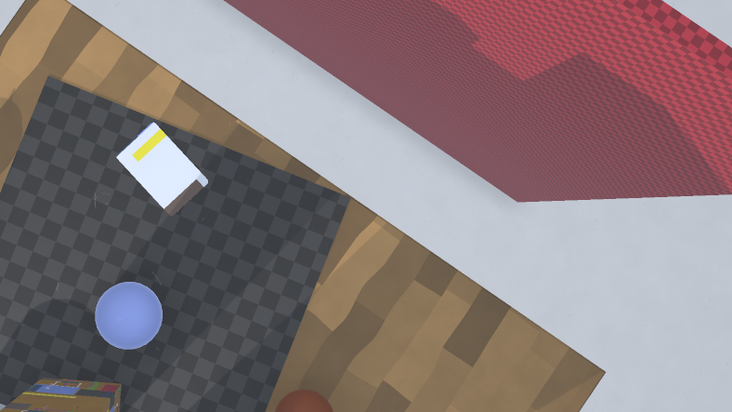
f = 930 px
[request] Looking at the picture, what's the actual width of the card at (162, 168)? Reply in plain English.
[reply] 5.3 centimeters wide.
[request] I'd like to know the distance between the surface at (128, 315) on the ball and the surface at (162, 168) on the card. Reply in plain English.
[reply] roughly 16.1 centimeters
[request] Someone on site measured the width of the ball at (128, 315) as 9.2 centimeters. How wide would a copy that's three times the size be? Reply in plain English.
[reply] It works out to 27.6 centimeters.
